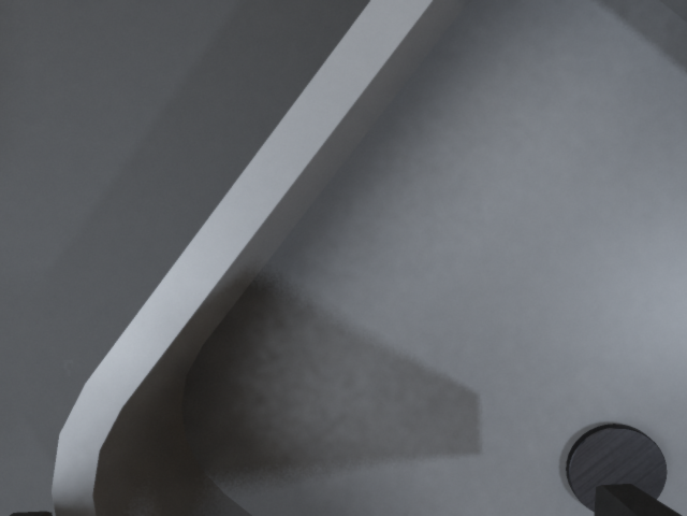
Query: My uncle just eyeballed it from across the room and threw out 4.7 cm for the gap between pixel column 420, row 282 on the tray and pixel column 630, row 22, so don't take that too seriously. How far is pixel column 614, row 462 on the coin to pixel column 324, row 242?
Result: 7.1 cm
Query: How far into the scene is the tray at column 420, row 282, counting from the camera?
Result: 10.1 cm
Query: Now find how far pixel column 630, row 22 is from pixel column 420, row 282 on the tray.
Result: 6.1 cm
